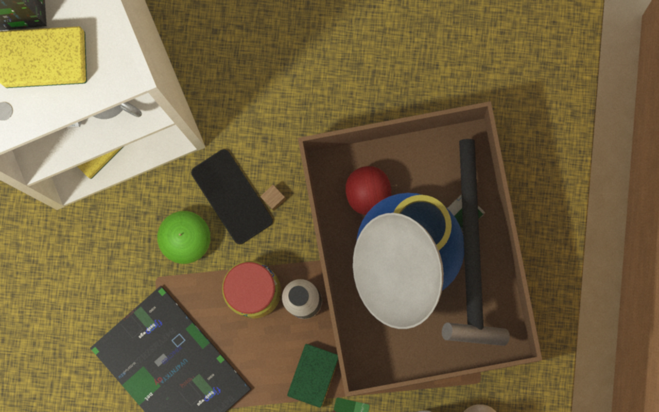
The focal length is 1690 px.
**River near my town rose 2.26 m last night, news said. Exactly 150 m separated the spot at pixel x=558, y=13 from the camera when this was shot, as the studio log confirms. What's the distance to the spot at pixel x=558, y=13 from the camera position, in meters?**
Roughly 2.71 m. The 150 m figure must have the wrong number or unit.

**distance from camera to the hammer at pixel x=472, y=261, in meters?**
About 2.6 m.

